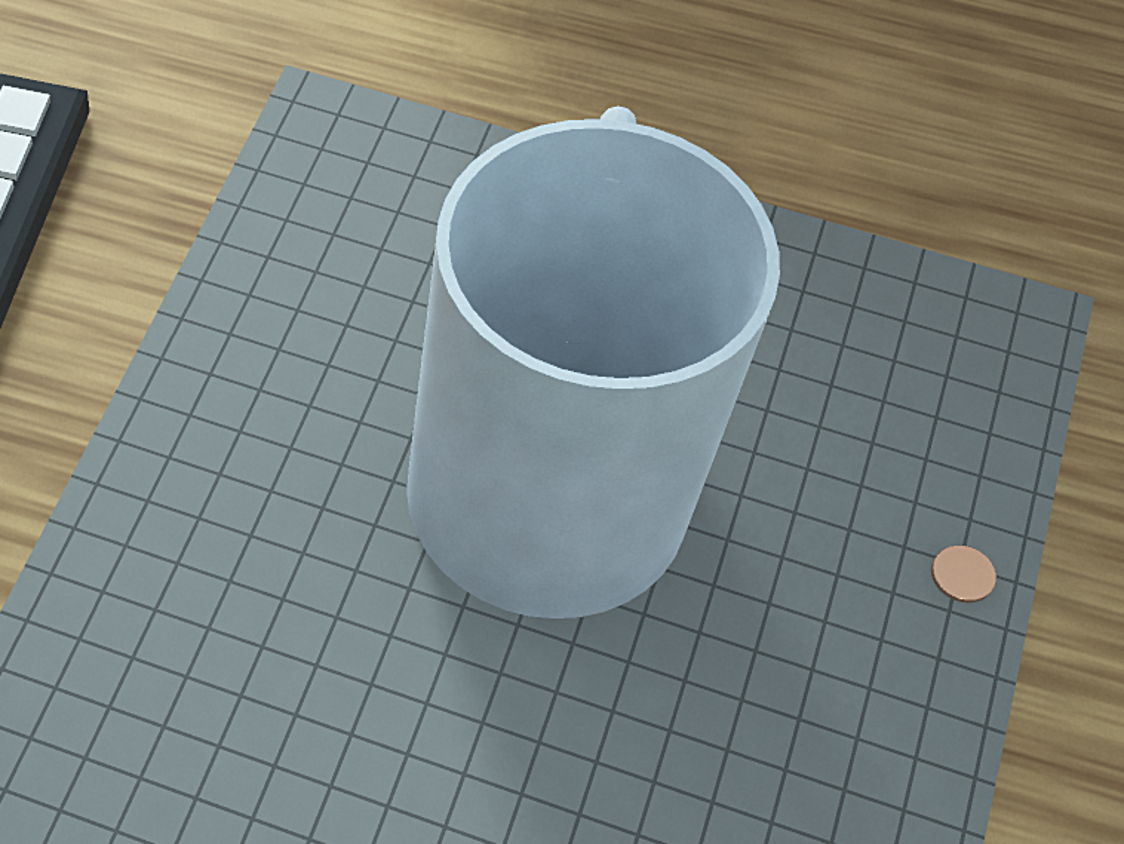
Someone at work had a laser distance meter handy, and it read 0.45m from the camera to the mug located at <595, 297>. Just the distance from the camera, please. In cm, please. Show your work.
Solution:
Distance from the camera: about 45.0 cm (given)
So the depth is 45.0 cm.
